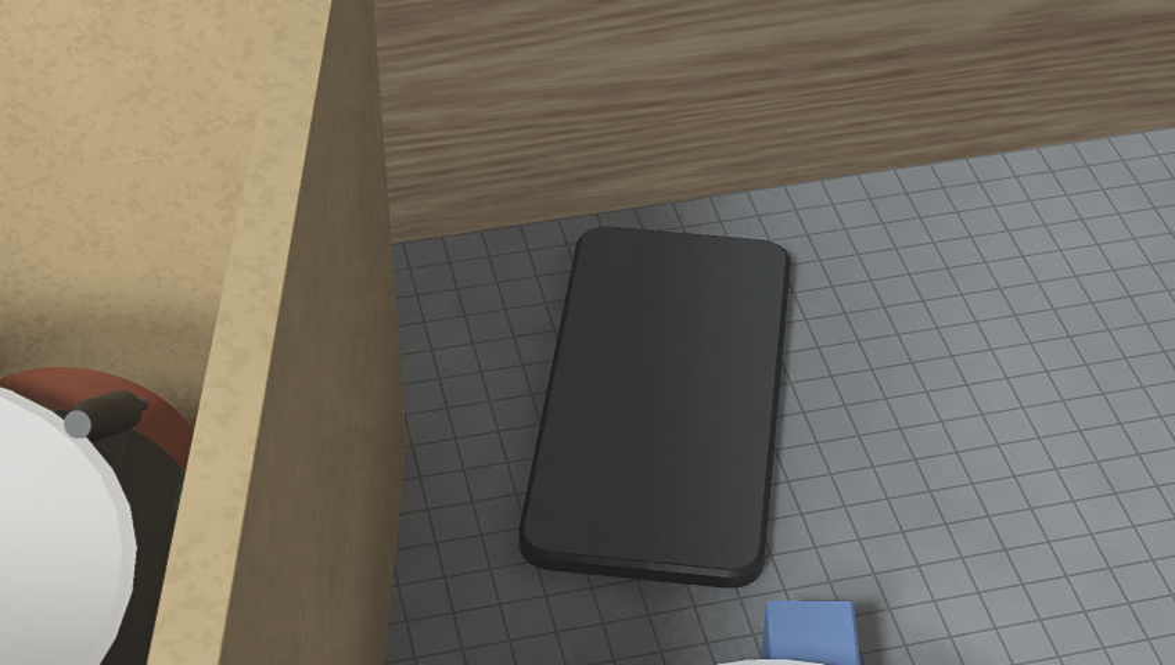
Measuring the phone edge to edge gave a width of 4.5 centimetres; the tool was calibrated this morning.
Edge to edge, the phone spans 4.5 centimetres.
